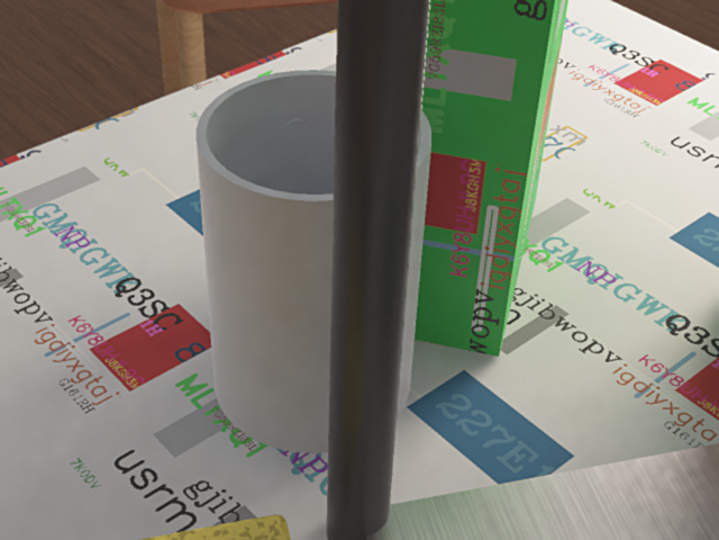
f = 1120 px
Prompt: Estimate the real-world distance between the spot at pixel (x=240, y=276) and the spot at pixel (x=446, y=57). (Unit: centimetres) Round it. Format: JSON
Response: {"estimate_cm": 9}

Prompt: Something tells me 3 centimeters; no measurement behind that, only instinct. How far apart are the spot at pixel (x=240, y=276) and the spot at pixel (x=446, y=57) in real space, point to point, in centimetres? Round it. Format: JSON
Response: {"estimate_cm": 9}

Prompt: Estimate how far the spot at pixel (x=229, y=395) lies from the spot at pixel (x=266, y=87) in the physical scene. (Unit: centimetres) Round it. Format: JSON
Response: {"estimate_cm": 11}

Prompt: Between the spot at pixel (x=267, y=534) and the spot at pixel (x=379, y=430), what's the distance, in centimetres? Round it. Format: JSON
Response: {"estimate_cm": 4}

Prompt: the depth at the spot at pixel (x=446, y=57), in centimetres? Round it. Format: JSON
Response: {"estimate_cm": 35}

